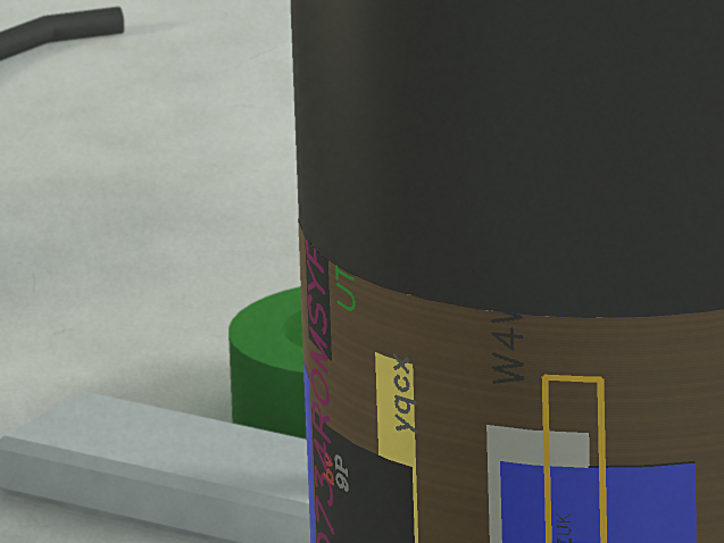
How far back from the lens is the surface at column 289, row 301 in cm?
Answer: About 117.5 cm.
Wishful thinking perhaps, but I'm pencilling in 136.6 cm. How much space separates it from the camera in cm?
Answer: About 117.5 cm.
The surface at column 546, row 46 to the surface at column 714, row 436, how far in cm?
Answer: About 5.9 cm.
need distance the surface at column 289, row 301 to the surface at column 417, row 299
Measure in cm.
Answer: About 38.6 cm.
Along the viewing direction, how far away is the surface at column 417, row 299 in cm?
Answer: About 79 cm.
